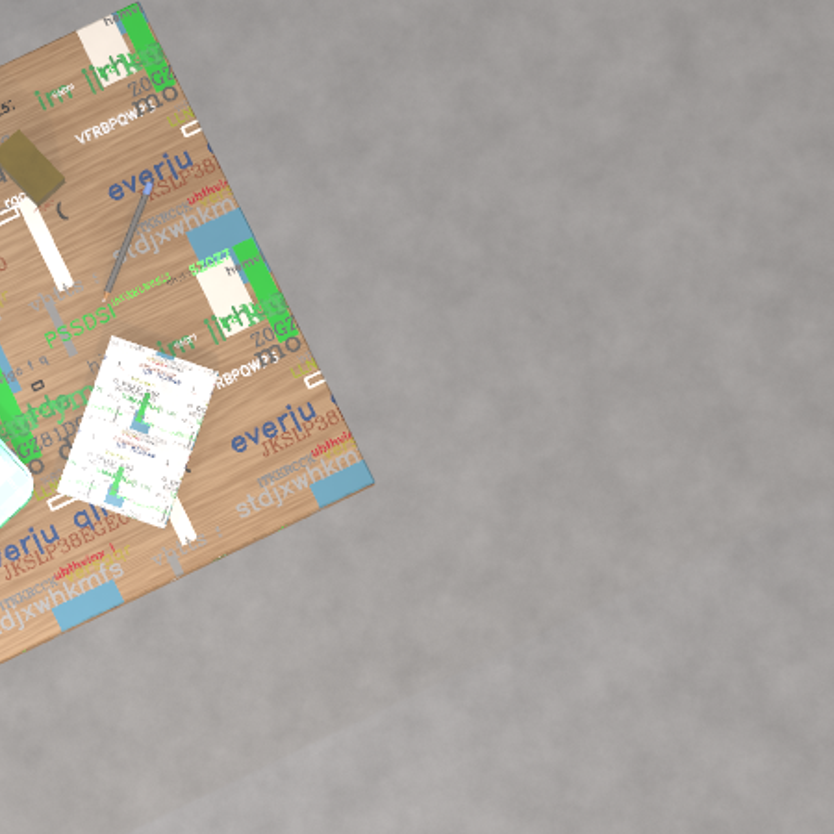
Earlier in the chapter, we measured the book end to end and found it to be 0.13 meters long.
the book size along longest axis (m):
0.13
